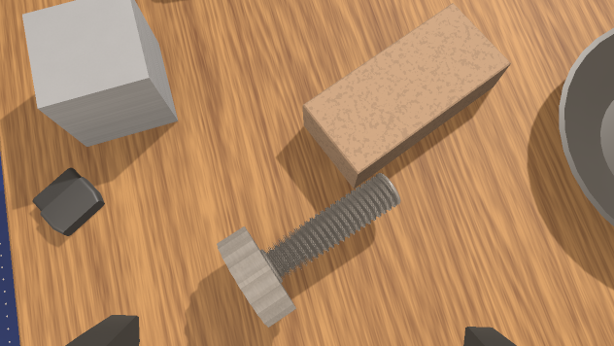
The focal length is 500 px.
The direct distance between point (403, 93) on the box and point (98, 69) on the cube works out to 15.6cm.
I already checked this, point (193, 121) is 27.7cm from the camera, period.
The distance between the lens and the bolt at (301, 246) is 22.9cm.
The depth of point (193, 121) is 27.7cm.
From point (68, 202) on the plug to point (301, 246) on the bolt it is 12.2cm.
